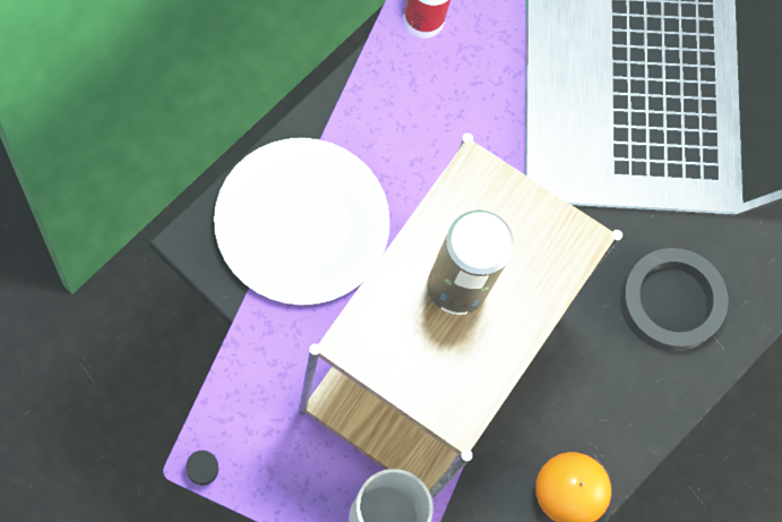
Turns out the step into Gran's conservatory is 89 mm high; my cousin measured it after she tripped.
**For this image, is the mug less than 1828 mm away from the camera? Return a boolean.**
True

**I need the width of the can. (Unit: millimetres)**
My estimate is 50 mm.

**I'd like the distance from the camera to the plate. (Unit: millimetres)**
The camera is 1600 mm from the plate.

